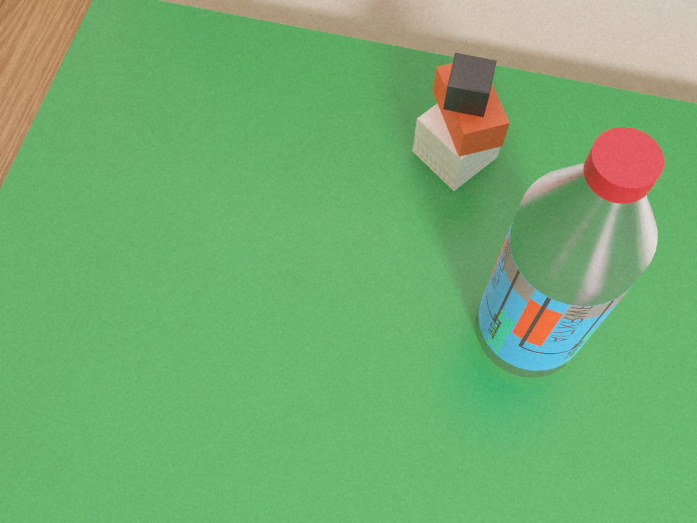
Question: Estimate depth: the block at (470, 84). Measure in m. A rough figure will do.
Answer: roughly 0.48 m

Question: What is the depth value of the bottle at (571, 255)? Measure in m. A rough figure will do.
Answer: roughly 0.37 m

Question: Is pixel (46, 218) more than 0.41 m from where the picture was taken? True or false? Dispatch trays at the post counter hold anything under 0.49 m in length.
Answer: true

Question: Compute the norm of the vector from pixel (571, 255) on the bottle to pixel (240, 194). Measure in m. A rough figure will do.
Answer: roughly 0.27 m

